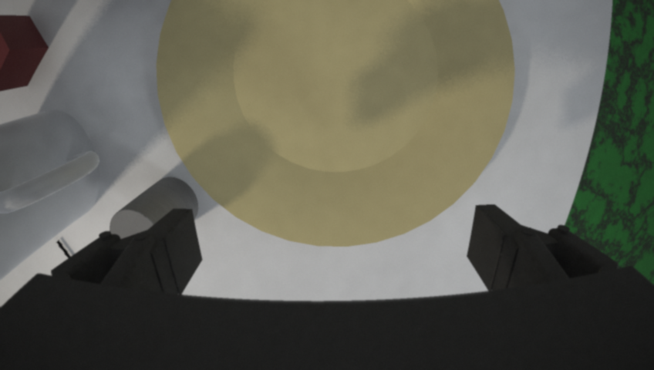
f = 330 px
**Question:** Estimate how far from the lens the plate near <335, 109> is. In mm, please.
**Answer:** The range from the camera to the plate near <335, 109> is 165 mm.

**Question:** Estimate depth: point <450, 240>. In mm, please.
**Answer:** Point <450, 240> has a depth from the camera of 194 mm.

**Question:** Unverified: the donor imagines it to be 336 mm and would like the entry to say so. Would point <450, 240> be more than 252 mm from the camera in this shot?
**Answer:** No.

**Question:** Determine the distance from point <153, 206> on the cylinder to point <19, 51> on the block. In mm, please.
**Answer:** A string stretched from point <153, 206> on the cylinder to point <19, 51> on the block would measure 139 mm.

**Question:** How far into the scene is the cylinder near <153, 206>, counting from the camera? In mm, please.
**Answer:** The cylinder near <153, 206> is at a depth of 149 mm.

